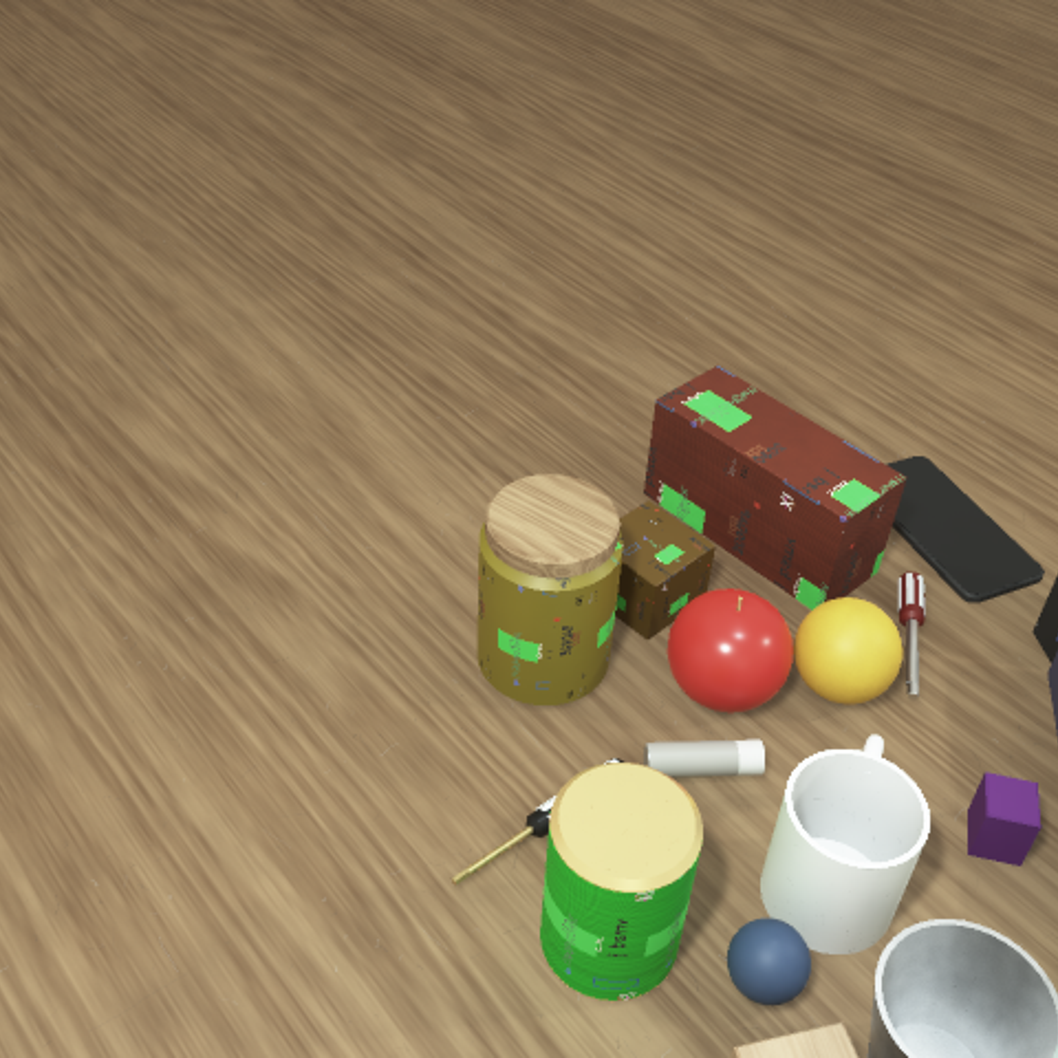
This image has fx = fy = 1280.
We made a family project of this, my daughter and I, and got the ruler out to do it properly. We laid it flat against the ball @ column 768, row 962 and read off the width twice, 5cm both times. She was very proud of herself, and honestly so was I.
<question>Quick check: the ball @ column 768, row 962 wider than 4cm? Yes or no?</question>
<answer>yes</answer>
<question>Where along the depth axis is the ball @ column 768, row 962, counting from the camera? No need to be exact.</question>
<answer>It's 78cm away.</answer>
